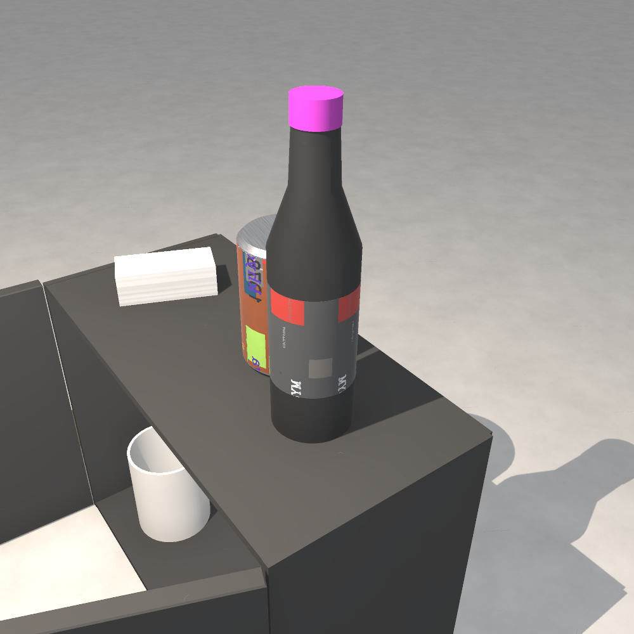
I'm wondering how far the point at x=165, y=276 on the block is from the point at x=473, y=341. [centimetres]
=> Around 63.6 centimetres
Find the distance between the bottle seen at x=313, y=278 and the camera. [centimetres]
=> Around 40.7 centimetres
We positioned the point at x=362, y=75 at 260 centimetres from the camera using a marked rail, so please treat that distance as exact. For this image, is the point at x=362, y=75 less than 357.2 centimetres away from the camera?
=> Yep
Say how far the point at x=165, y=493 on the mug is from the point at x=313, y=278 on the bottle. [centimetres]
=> Around 41.5 centimetres
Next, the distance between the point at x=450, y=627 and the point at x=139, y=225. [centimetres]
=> Around 110.6 centimetres
